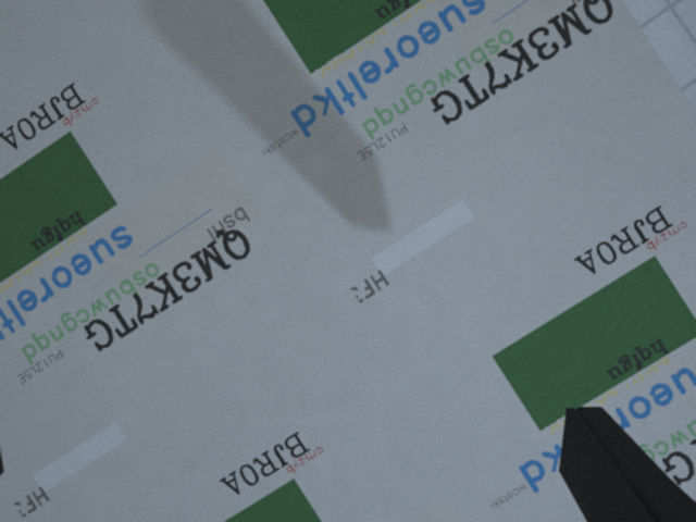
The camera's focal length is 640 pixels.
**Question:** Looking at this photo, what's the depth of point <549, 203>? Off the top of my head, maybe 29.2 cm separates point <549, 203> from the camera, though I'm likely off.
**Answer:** 15.3 cm

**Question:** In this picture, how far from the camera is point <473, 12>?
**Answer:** 15.2 cm

